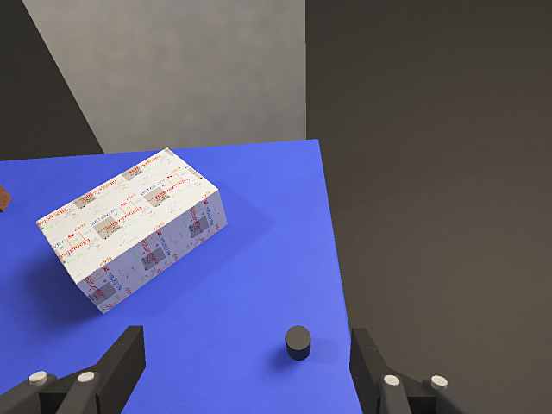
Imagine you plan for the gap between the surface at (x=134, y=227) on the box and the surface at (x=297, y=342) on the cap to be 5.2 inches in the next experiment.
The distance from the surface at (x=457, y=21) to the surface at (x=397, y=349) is 77.1 inches.
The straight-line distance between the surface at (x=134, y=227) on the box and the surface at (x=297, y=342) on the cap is 7.2 inches.
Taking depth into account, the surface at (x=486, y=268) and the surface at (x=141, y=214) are 39.5 inches apart.
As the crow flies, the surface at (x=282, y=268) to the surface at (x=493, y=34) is 85.9 inches.
